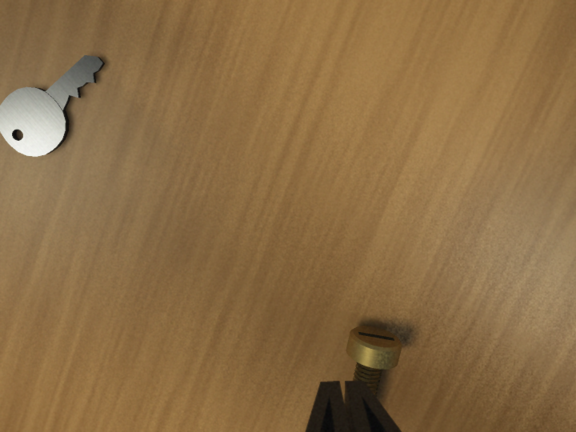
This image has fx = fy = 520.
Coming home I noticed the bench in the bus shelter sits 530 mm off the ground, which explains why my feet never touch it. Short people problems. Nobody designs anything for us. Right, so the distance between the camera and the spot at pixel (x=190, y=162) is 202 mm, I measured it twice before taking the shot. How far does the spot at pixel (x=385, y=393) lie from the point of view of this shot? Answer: 221 mm
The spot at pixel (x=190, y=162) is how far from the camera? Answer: 202 mm
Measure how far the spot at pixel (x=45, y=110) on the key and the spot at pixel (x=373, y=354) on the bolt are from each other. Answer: 153 mm
